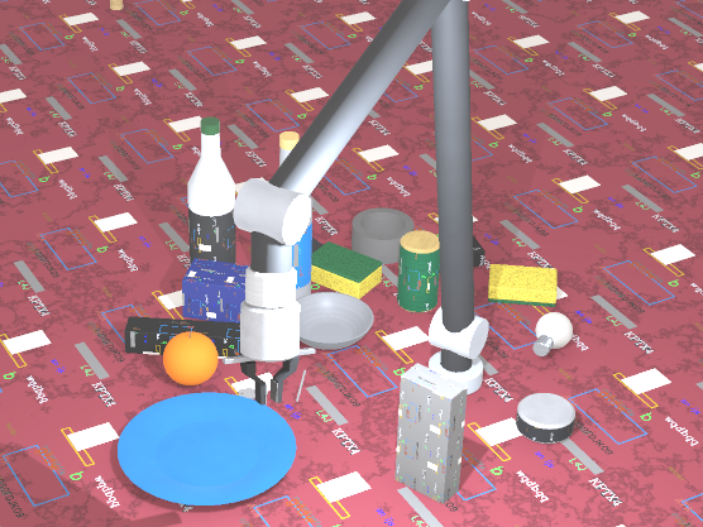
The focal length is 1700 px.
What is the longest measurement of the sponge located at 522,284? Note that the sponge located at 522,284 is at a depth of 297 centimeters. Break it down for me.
Distance ≈ 297.0 cm (given)
Opposite edges: (490, 282), (556, 288)
Apparent size = √((556 - 490)² + (288 - 282)²) = 66 px
Real size = distance × apparent size / focal length = 297.0 × 66 / 1700 = 11.5 cm
